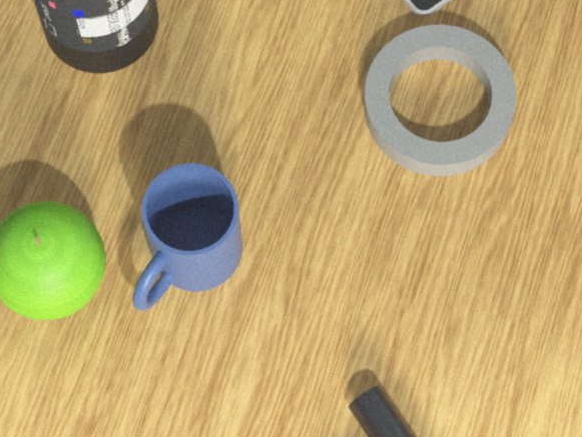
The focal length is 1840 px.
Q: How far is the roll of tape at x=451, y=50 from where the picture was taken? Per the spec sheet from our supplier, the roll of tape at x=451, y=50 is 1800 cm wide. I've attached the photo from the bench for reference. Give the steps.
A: 1800 cm can't be right, so I'll go by the picture.
Physical size: about 11.1 cm
Opposite edges: (363, 100), (515, 100)
Apparent size = 515 - 363 = 152 px
Distance = focal length * physical size / apparent size = 1840 * 11.1 / 152 = 134.4 cm
